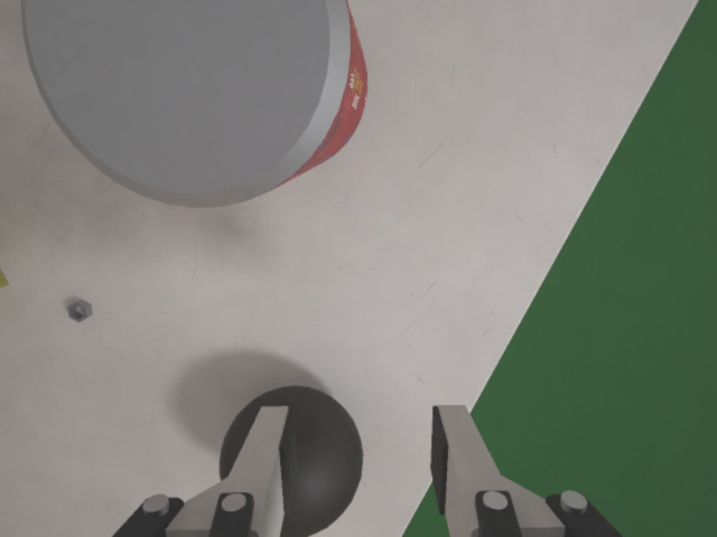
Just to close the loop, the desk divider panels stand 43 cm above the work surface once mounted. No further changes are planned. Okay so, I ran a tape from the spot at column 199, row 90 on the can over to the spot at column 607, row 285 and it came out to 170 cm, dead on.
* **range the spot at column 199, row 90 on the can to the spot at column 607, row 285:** 170 cm.
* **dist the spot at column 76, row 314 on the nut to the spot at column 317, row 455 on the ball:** 19.8 cm.
